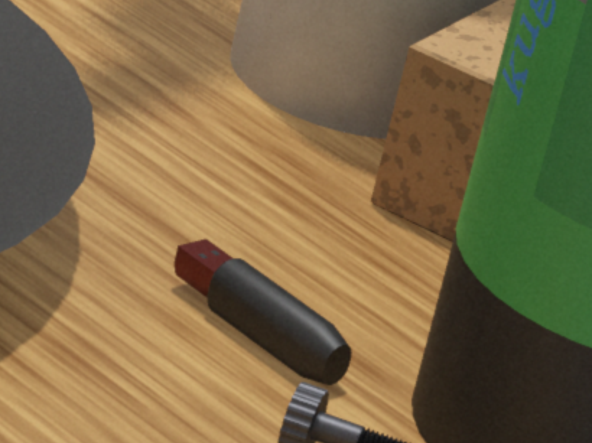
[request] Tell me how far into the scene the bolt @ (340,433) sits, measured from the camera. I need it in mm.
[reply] The z-distance from the camera to the bolt @ (340,433) is 706 millimeters.
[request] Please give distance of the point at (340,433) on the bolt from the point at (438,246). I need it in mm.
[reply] From the point at (340,433) on the bolt to the point at (438,246) it is 106 millimeters.
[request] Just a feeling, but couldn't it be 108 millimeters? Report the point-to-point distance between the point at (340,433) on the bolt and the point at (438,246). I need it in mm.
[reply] A straight line from the point at (340,433) on the bolt to the point at (438,246) would be 106 millimeters long.
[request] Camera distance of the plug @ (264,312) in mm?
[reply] Seen from the camera, the plug @ (264,312) lies at a depth of 740 millimeters.
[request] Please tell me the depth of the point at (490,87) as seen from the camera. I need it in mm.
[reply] The depth of the point at (490,87) is 788 millimeters.
